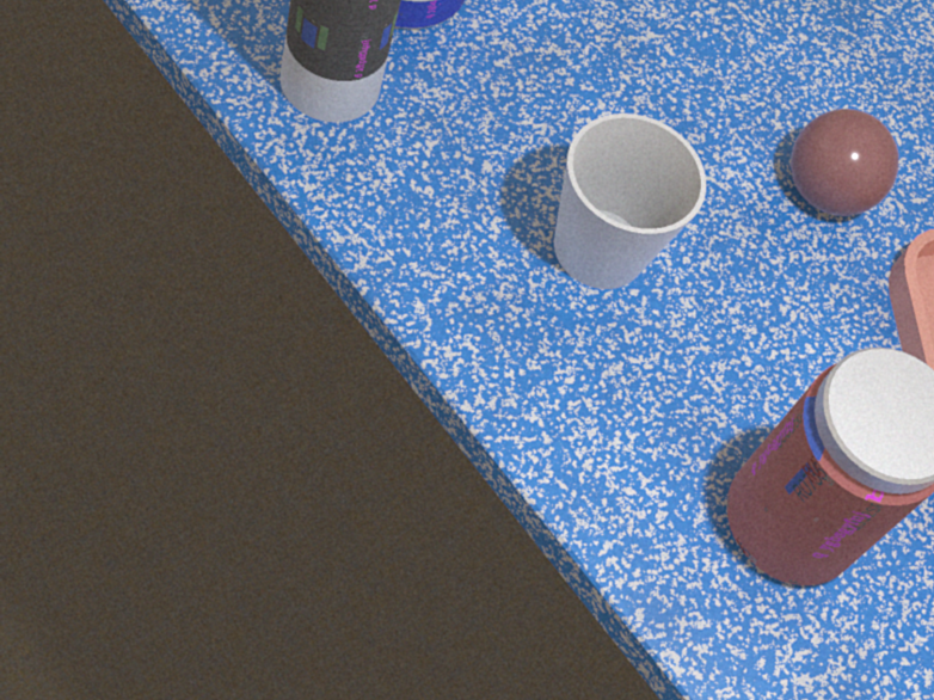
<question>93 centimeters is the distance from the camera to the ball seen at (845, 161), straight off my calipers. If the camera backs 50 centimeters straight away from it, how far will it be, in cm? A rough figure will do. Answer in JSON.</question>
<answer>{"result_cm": 143}</answer>
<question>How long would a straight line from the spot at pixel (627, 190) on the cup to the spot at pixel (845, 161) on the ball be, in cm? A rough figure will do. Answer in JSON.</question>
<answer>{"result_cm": 13}</answer>
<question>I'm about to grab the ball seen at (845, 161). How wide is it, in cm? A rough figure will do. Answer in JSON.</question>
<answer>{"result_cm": 6}</answer>
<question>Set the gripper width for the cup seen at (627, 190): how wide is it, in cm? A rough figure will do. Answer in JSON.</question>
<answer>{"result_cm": 8}</answer>
